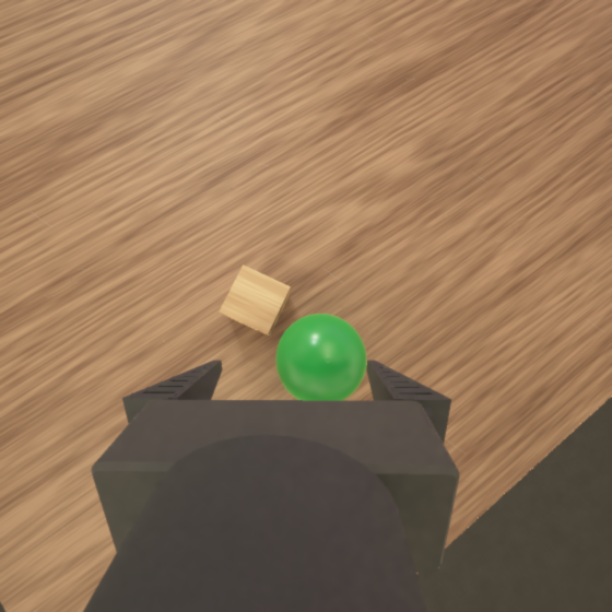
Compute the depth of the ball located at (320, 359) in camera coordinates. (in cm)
15.3 centimetres

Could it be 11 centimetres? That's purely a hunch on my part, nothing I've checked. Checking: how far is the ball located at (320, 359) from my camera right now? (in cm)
15.3 centimetres

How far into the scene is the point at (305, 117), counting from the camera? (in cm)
23.6 centimetres

